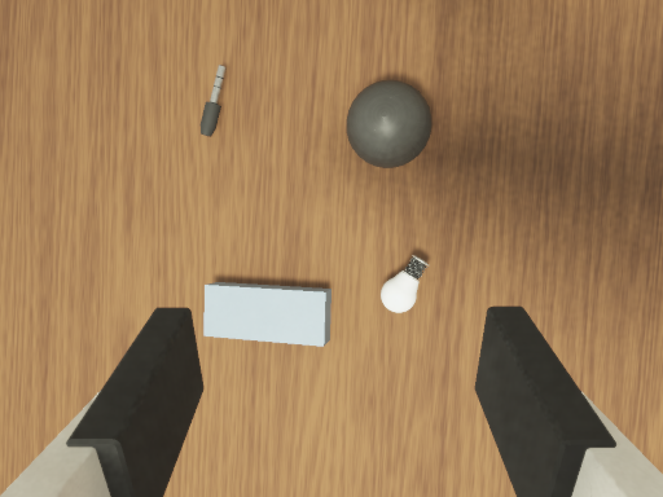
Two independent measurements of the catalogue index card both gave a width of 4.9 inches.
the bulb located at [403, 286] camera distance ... 12.3 inches.
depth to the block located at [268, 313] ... 13.2 inches.
